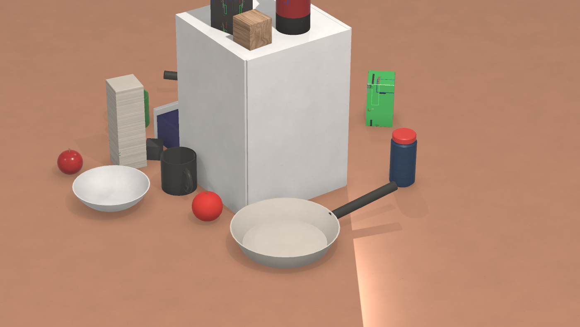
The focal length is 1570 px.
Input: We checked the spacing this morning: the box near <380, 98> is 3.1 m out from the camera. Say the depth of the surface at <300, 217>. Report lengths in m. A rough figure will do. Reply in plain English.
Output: The surface at <300, 217> is at a depth of 2.8 m.
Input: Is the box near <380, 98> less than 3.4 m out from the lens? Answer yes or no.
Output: yes
